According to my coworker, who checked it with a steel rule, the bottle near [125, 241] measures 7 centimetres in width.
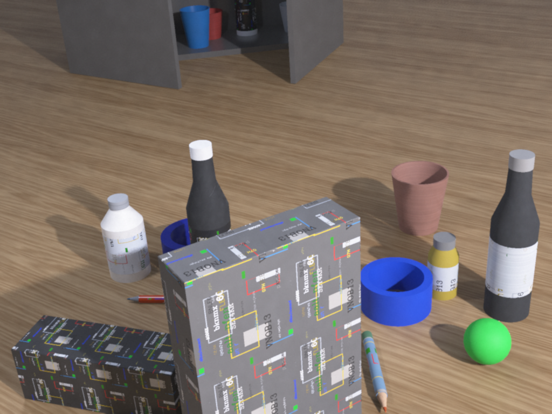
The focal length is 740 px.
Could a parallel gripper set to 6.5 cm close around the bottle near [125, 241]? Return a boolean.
False
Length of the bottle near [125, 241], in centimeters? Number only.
15.6
